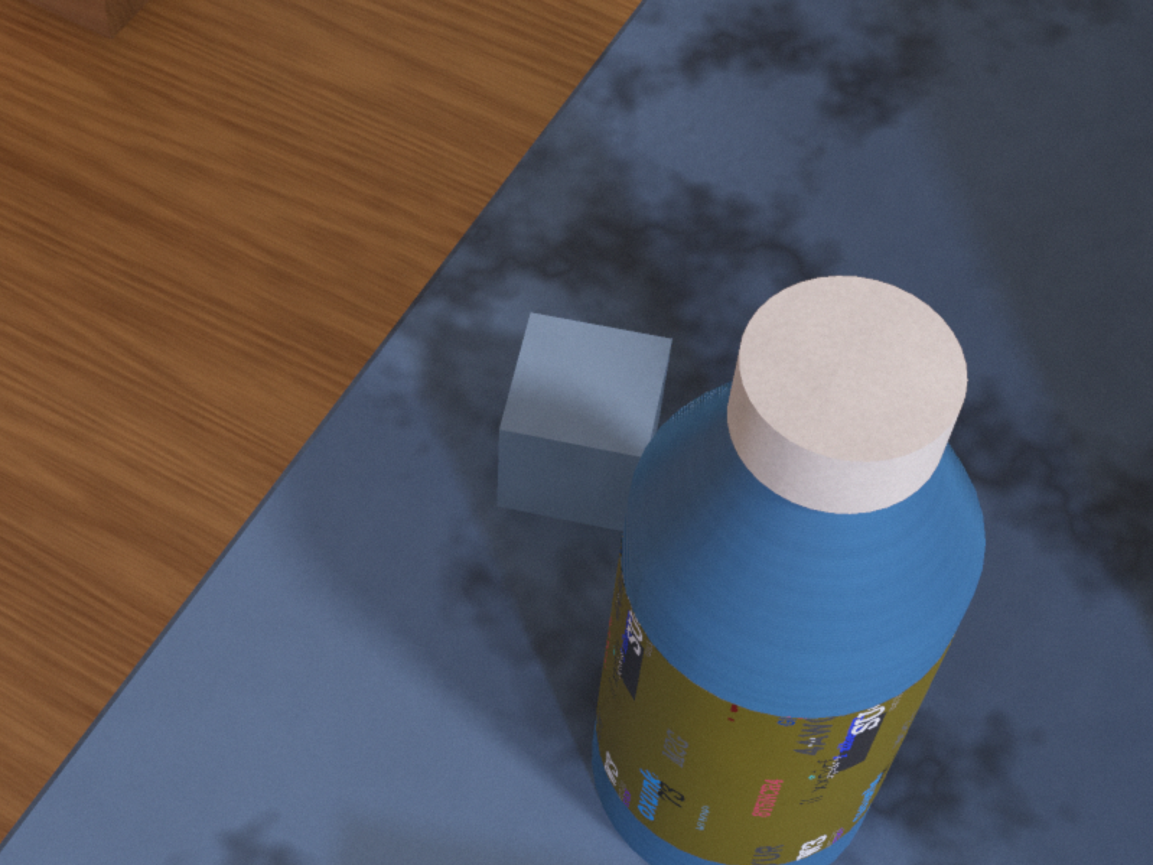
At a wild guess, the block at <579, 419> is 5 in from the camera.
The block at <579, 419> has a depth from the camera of 15 in.
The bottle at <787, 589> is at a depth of 10 in.
